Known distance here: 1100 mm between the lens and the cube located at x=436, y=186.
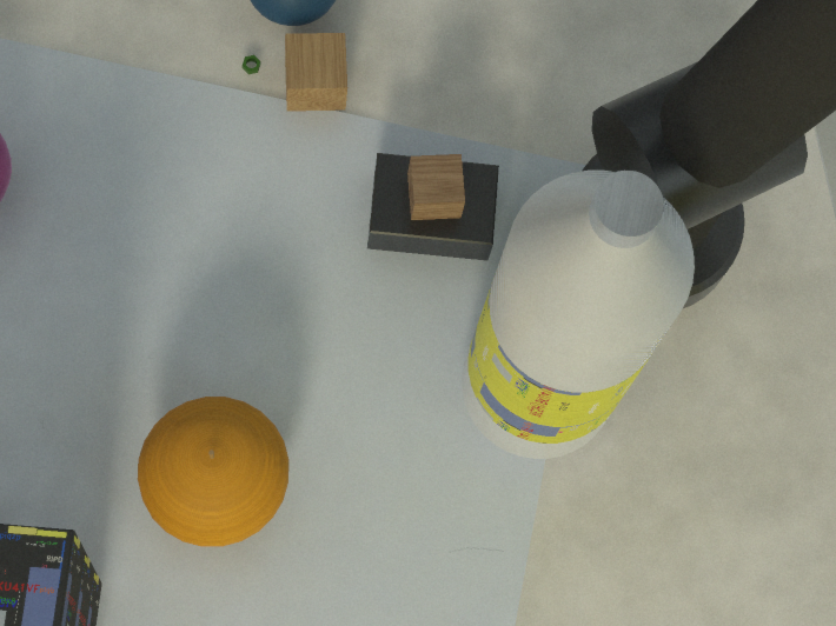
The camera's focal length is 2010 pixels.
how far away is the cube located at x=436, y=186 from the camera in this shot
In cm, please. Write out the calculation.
Distance from the camera = 110.0 cm (as stated)
So the depth is 110.0 cm.
